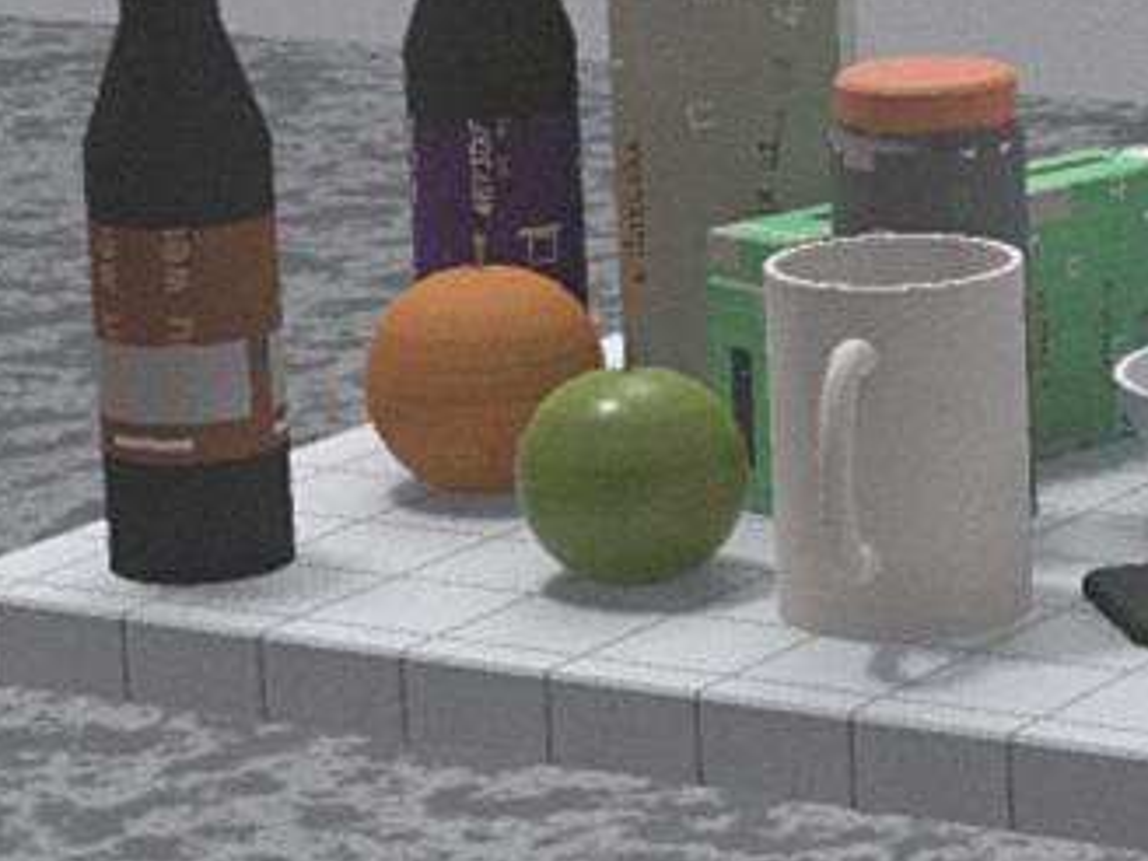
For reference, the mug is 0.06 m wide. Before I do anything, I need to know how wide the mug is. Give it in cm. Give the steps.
Actual size = 6.0 cm (given)
There's nothing to calculate: the width is 6.0 cm.
